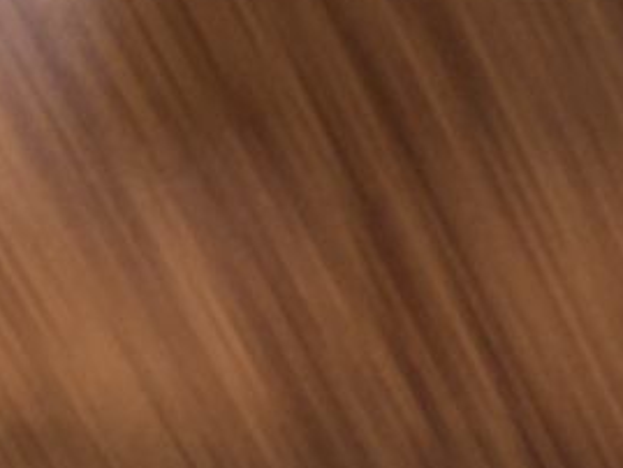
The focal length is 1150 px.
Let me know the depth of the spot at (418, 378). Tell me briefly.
The depth of the spot at (418, 378) is 161 mm.

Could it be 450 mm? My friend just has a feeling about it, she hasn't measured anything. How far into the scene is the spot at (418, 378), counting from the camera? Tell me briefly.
The depth of the spot at (418, 378) is 161 mm.

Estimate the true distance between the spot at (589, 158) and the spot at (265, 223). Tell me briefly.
Going straight from the spot at (589, 158) to the spot at (265, 223) covers 44 mm.

